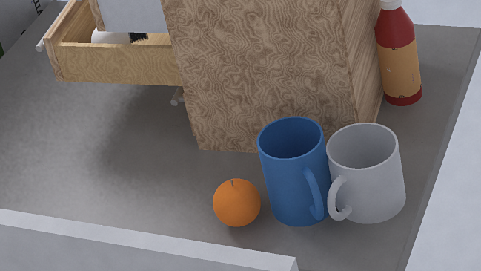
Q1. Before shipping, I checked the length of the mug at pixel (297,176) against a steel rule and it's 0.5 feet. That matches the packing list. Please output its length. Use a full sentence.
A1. The longest visible dimension of the mug at pixel (297,176) is 0.5 feet.

